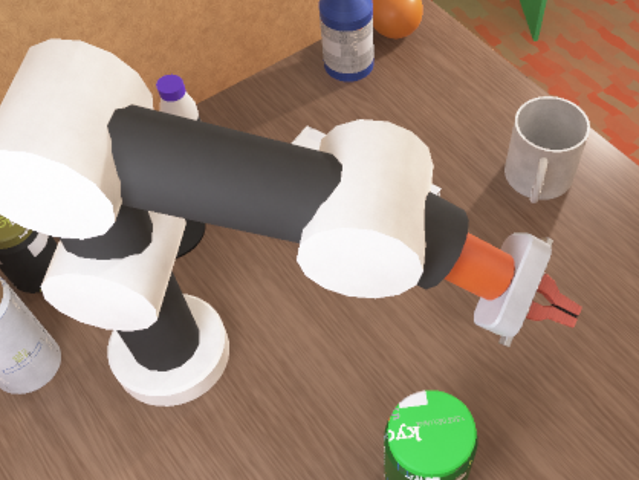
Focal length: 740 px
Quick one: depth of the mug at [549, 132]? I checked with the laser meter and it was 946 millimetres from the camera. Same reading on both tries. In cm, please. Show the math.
Distance ~ 94.6 cm (given)
So the depth is 94.6 cm.
